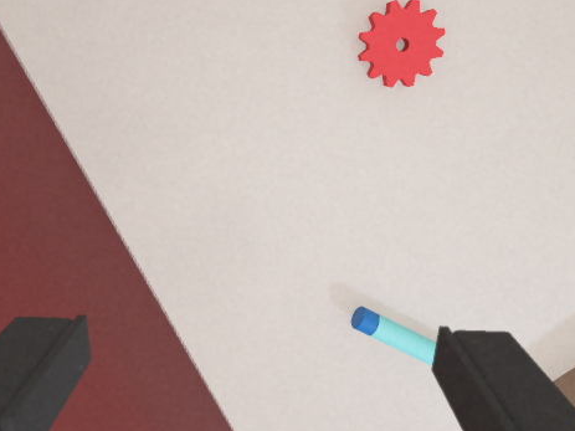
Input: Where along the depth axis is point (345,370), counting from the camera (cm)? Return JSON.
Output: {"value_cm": 36.1}
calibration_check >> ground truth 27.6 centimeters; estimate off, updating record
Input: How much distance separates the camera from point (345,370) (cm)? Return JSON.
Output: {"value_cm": 27.6}
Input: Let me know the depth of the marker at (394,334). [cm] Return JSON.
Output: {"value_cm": 25.1}
